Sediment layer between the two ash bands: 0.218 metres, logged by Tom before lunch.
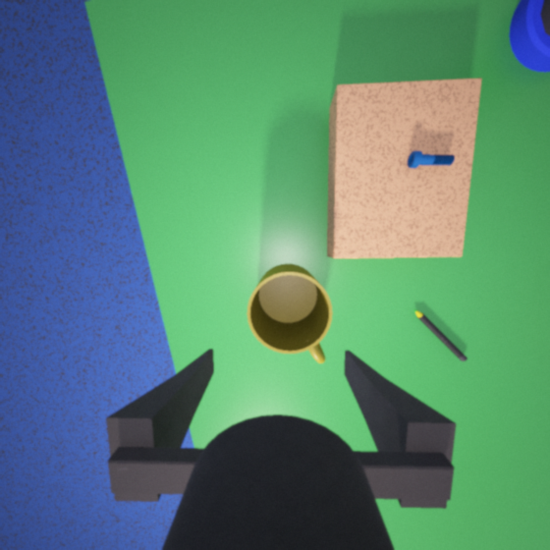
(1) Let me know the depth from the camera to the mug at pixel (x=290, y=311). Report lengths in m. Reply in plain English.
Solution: Estimated at 0.292 metres.
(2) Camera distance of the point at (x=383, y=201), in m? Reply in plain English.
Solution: Around 0.233 metres.
